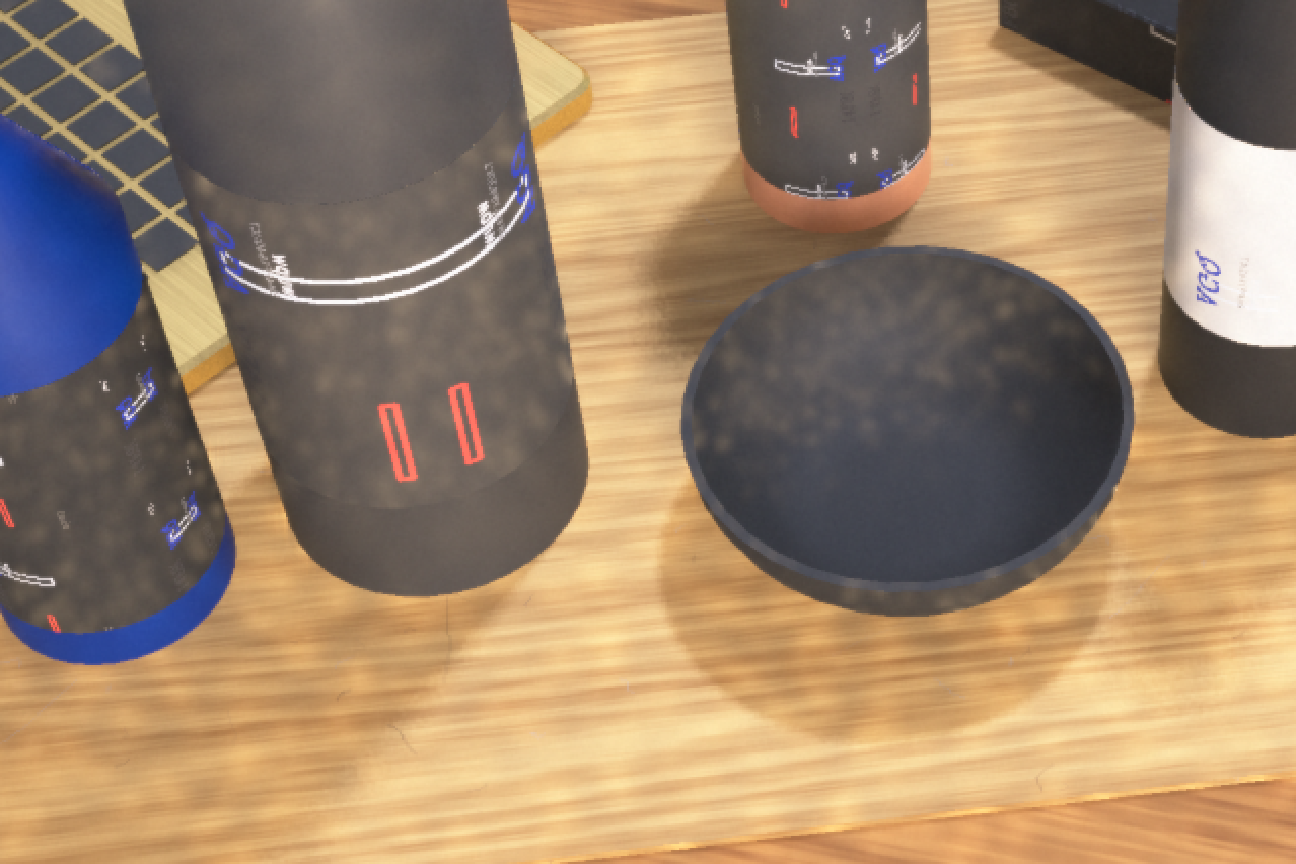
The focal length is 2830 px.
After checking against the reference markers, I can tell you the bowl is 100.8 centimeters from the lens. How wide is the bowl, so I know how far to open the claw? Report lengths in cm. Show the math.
Distance ≈ 100.8 cm (your figure)
Edge pixels: (682, 430), (1132, 430)
Size in pixels = 1132 − 682 = 450 px
True size = distance × size in pixels / focal length = 100.8 × 450 / 2830 = 16.0 cm
